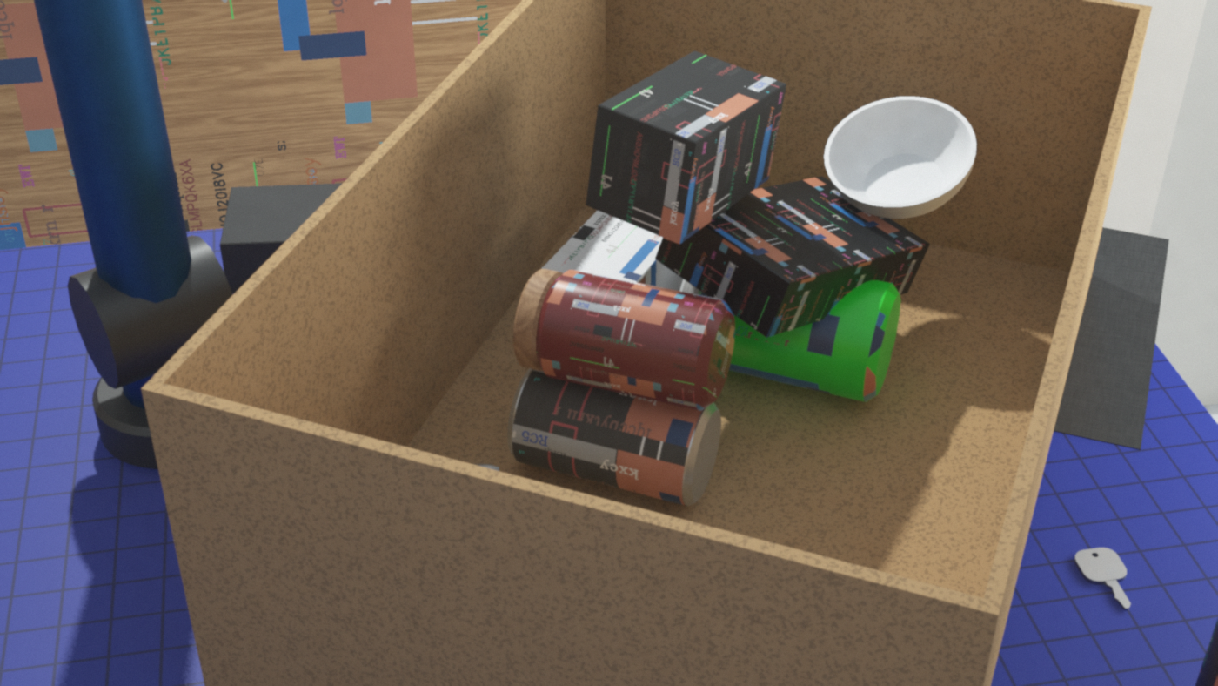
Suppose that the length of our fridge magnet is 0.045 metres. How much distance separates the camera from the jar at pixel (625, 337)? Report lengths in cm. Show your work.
True size ≈ 13.3 cm
Edges: (515, 315), (731, 359)
Size in pixels = √((731 − 515)² + (359 − 315)²) = 220 px
Focal length ≈ 1620 px
Distance = focal length × true size / size in pixels = 1620 × 13.3 / 220 = 97.9 cm
